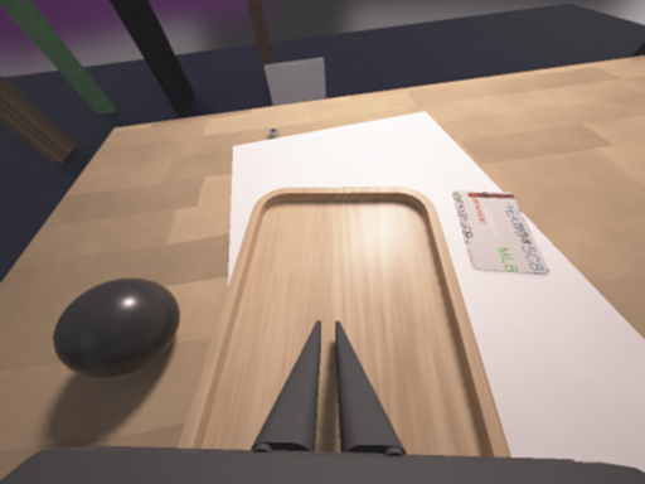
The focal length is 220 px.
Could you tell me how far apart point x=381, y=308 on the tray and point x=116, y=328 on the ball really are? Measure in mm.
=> approx. 153 mm
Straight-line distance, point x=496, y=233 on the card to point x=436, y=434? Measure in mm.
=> approx. 155 mm
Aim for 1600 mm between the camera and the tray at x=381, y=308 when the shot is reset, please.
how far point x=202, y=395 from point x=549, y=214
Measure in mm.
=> approx. 300 mm
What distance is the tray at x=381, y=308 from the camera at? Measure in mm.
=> approx. 155 mm
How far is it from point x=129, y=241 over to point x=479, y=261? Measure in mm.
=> approx. 310 mm
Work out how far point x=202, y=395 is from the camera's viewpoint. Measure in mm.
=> approx. 125 mm
